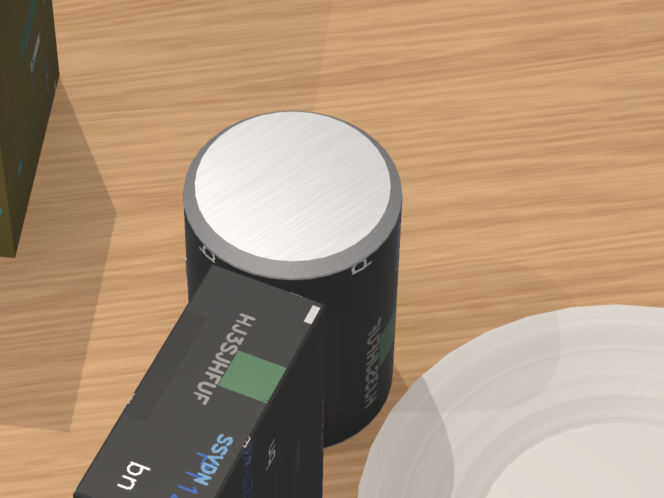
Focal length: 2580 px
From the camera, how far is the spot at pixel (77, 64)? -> 1050 mm
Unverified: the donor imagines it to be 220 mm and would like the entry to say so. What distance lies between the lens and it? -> 1050 mm
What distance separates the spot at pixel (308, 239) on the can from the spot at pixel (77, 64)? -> 231 mm
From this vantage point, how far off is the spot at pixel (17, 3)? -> 941 mm
